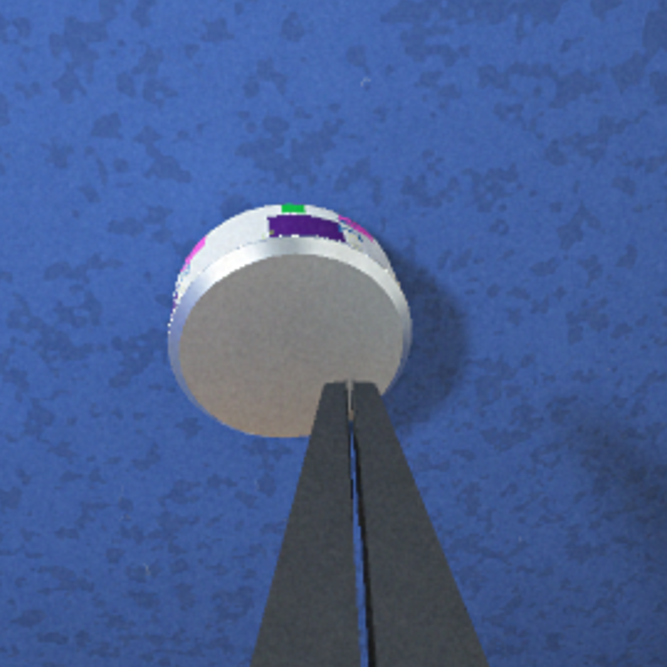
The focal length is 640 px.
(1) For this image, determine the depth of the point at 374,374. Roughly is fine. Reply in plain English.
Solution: 23 centimeters from the camera.
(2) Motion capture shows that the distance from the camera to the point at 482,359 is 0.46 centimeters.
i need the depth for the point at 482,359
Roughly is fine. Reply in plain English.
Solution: It looks closer to 28 centimeters, so I'd double-check that 0.46 centimeters.
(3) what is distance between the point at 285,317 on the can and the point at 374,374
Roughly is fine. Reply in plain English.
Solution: I'd say 4 centimeters.
